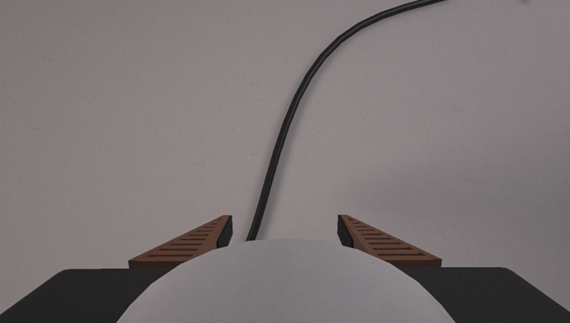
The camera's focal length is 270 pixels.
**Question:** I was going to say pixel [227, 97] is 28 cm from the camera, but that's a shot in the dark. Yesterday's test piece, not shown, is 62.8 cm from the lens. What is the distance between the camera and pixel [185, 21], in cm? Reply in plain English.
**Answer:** Roughly 22.2 cm.

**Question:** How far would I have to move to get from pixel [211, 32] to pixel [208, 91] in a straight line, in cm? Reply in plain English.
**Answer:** That's roughly 5.3 cm.

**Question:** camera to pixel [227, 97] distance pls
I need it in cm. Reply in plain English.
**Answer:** It's about 20.9 cm away.

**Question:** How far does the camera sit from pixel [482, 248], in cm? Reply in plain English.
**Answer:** It's roughly 19.3 cm from the lens.

